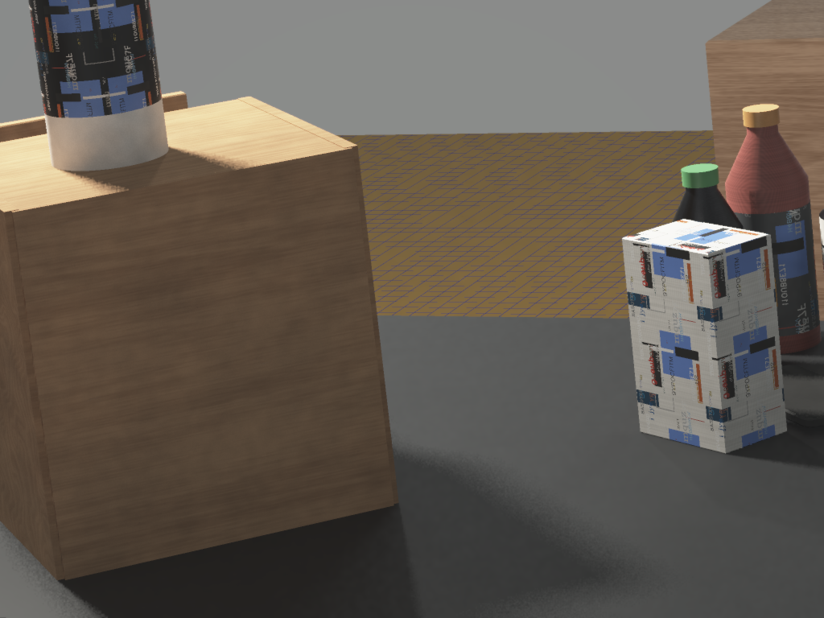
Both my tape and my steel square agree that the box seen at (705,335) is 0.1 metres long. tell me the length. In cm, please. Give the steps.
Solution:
Actual span ≈ 10.0 cm (given)
Answer: 10.0 cm
